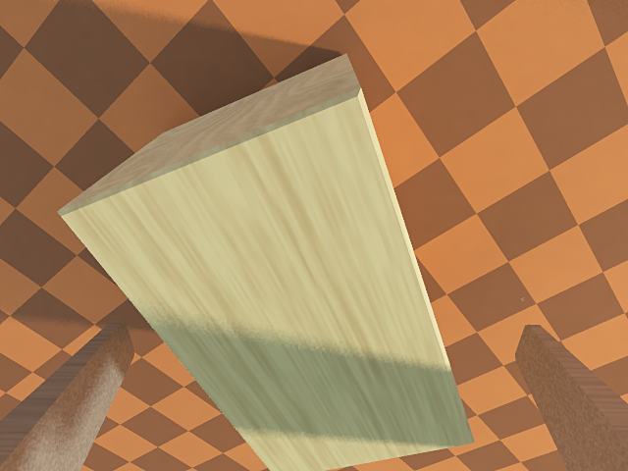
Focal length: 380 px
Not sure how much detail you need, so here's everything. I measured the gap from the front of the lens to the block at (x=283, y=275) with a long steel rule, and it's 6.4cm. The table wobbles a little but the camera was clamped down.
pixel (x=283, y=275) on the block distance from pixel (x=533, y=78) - 7.6cm
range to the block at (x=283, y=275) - 6.4cm
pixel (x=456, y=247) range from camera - 11.4cm
